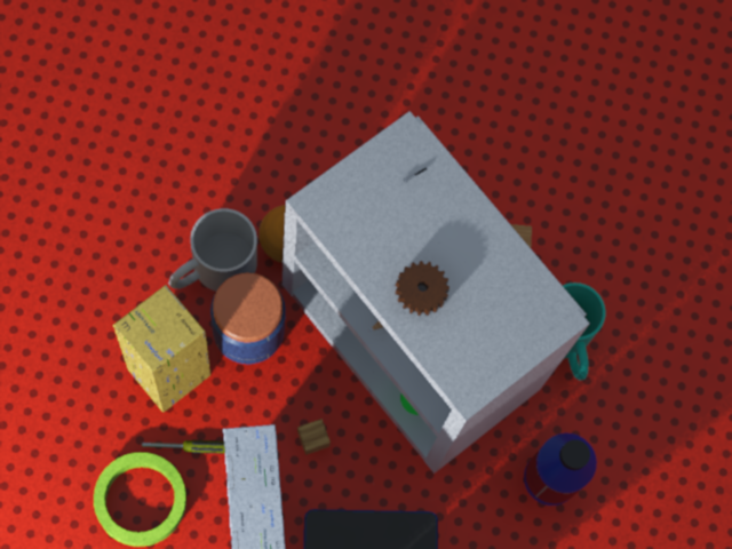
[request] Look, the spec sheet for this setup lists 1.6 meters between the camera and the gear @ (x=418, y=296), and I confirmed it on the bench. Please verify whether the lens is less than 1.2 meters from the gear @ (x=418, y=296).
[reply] No.
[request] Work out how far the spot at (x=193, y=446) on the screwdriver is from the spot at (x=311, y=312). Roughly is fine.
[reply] 0.2 meters.
